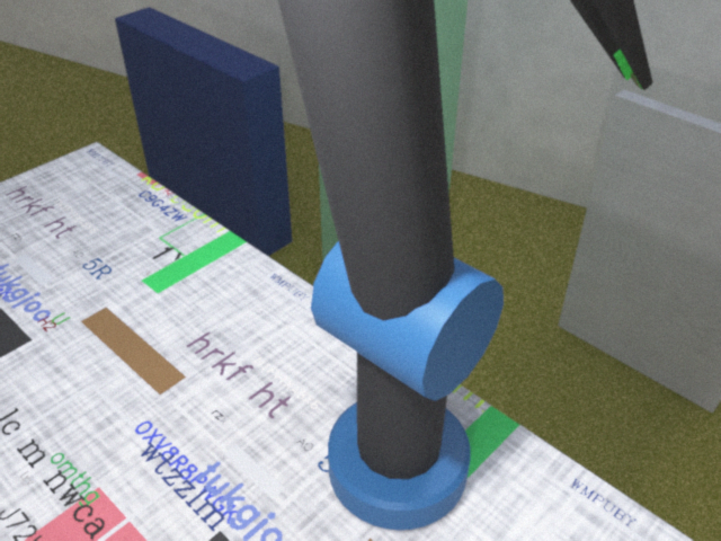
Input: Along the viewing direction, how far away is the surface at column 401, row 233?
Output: 38.5 cm.
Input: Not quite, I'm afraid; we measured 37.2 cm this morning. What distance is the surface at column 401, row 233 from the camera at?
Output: That's 37.2 cm.
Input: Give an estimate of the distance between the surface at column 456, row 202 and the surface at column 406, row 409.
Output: 197.4 cm
